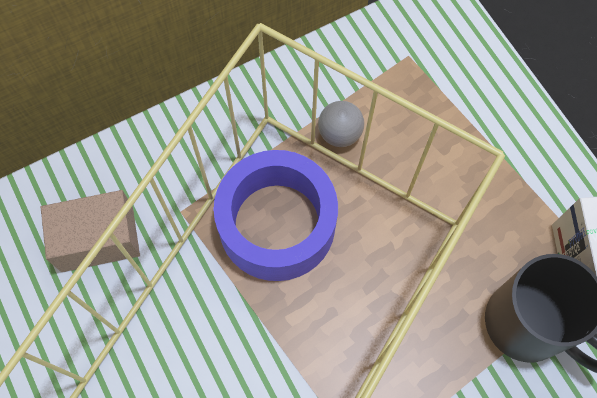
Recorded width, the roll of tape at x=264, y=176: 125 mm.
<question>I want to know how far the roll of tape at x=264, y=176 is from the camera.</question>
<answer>About 795 mm</answer>
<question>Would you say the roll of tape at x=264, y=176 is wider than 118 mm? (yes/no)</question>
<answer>Yes</answer>
